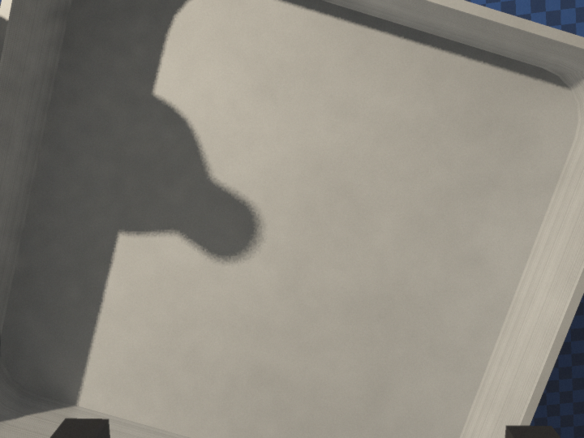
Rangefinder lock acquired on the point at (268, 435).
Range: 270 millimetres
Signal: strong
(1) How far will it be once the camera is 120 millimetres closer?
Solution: 150 millimetres
